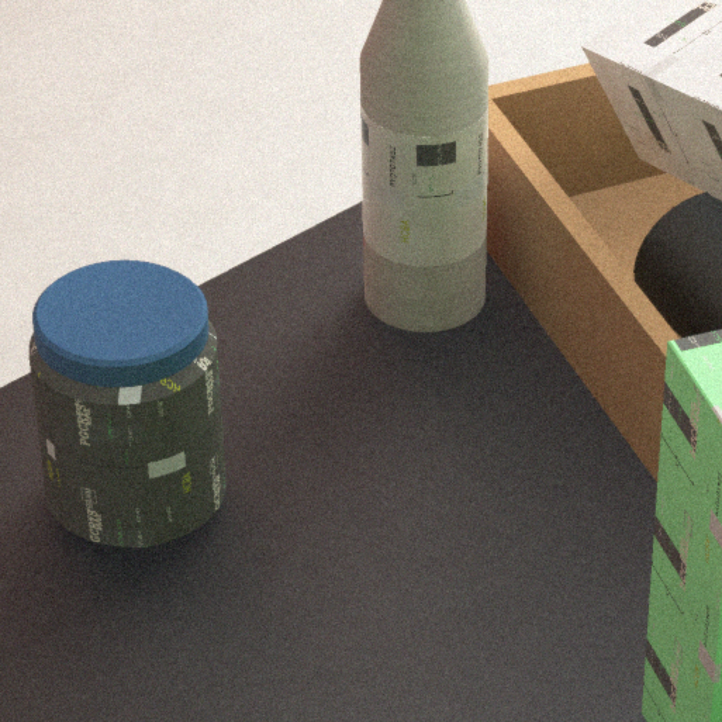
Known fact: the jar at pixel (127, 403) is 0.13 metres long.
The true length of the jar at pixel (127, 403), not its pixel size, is 0.13 metres.
